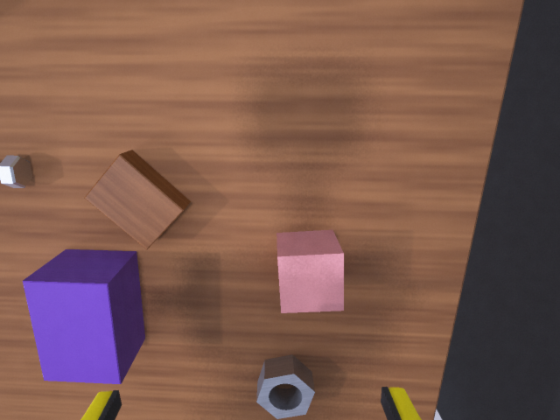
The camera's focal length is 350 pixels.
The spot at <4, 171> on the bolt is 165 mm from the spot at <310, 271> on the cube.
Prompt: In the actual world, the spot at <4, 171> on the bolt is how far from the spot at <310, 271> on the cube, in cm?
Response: 16.5

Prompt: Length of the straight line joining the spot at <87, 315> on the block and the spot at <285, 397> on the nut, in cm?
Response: 13.5

